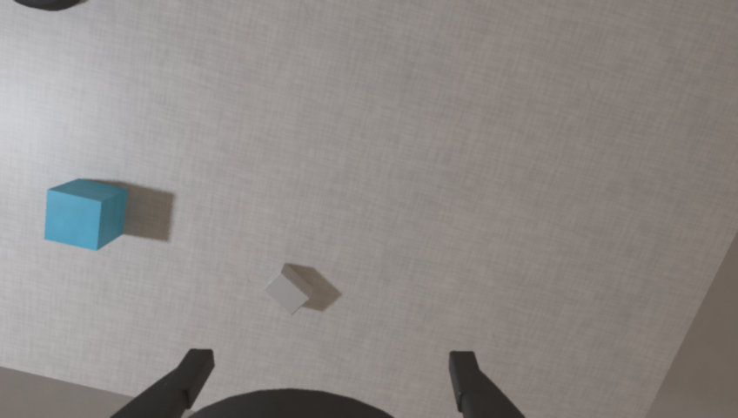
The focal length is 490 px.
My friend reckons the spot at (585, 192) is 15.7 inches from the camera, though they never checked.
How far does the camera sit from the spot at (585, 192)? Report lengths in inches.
19.4 inches

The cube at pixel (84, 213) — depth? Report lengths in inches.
17.8 inches

